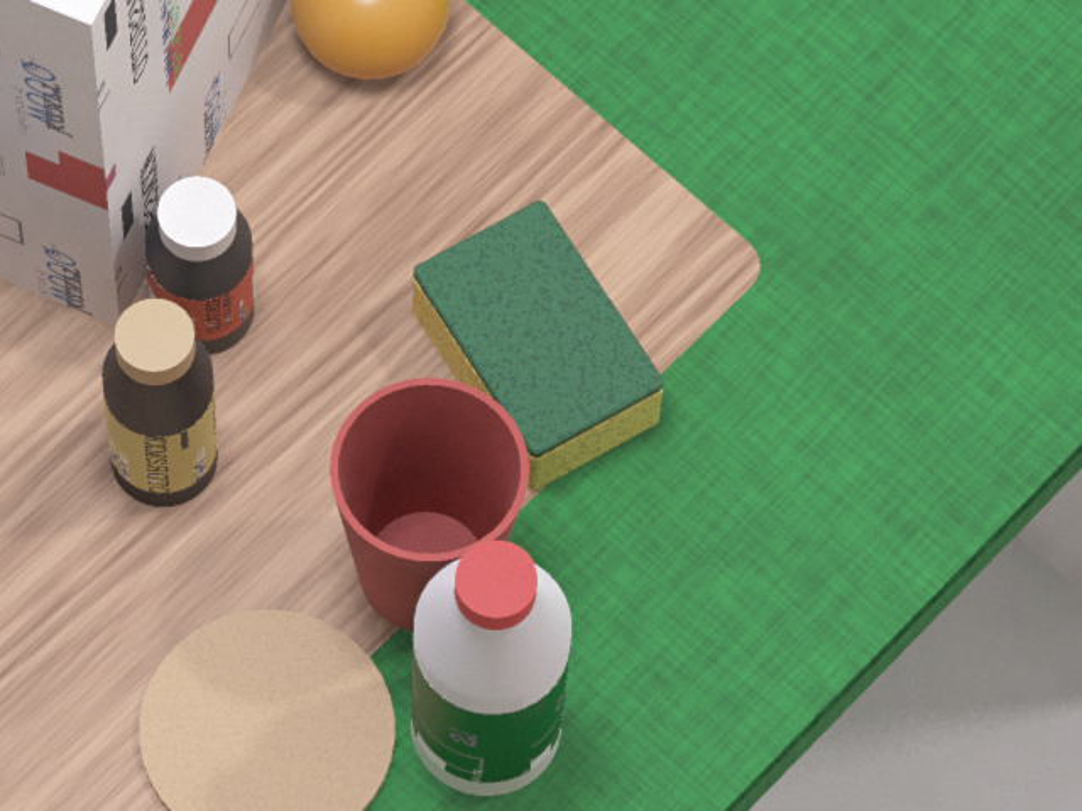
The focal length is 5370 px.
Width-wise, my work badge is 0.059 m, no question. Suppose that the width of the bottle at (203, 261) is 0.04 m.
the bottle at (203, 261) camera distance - 2.04 m
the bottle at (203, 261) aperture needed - 0.04 m
